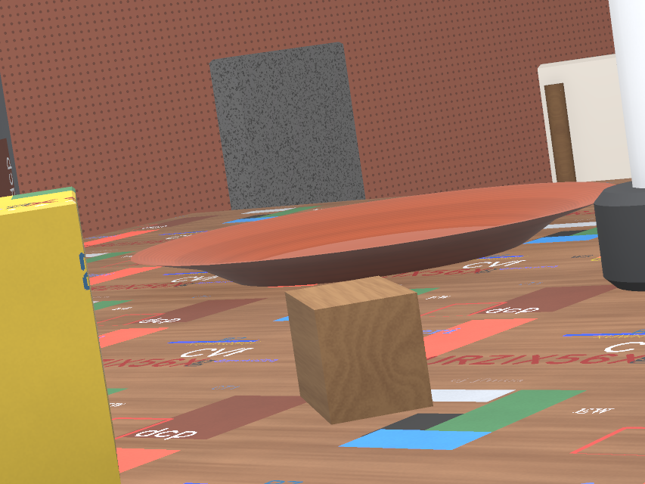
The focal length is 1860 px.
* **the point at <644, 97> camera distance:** 648 mm
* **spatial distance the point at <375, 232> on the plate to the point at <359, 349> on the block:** 445 mm
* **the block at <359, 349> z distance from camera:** 497 mm
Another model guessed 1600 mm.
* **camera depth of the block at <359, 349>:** 497 mm
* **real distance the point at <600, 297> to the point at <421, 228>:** 288 mm
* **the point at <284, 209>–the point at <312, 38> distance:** 3583 mm
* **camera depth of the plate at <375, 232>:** 940 mm
